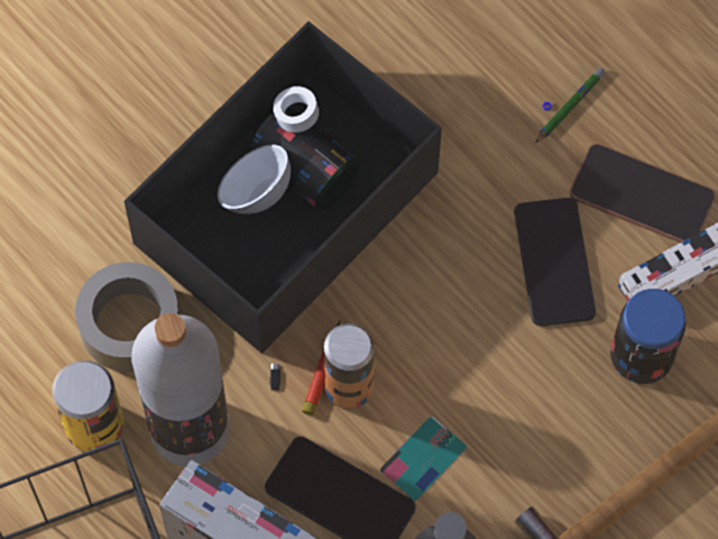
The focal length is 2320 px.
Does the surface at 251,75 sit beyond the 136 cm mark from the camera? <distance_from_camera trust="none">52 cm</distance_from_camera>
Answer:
yes
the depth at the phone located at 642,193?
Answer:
about 267 cm
